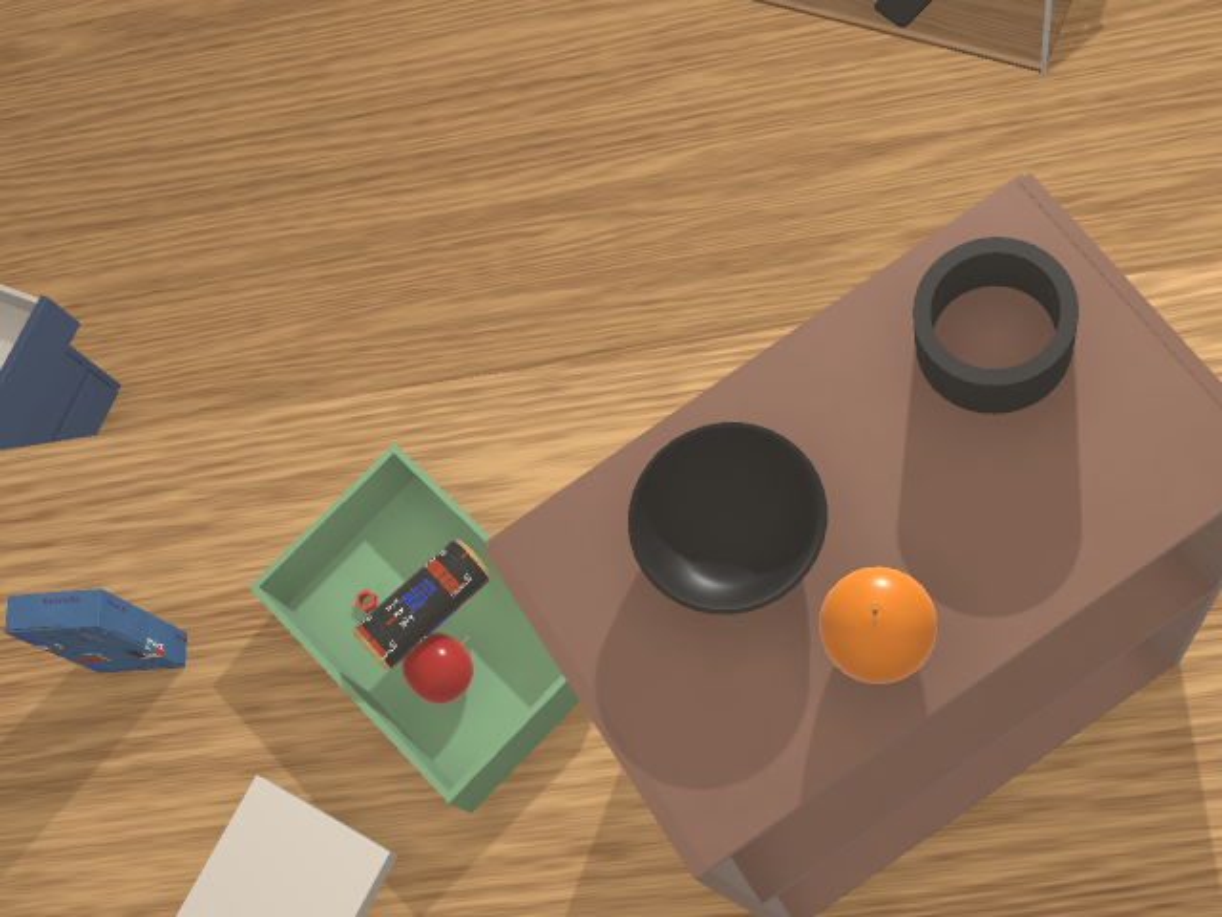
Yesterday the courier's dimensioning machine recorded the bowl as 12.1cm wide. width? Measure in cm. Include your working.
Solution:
True size ~ 12.1 cm (given)
Answer: 12.1 cm
